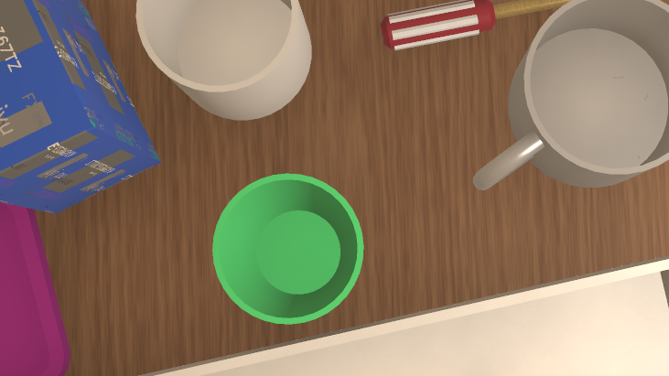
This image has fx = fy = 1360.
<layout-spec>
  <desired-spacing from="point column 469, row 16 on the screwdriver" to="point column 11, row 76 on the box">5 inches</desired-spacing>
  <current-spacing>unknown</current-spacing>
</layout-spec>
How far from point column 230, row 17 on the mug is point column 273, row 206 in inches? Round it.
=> ~4 inches
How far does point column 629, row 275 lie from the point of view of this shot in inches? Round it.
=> ~26 inches
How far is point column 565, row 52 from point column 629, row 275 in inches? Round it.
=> ~6 inches
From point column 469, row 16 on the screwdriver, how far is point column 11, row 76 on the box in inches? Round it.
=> ~10 inches
